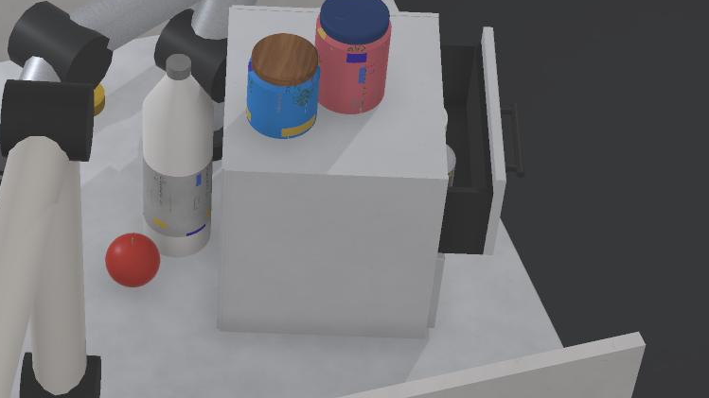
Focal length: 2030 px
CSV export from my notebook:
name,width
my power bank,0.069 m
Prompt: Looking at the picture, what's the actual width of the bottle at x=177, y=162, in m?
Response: 0.09

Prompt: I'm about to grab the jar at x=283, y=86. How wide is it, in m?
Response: 0.08

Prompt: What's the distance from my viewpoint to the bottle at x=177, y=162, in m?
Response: 2.5

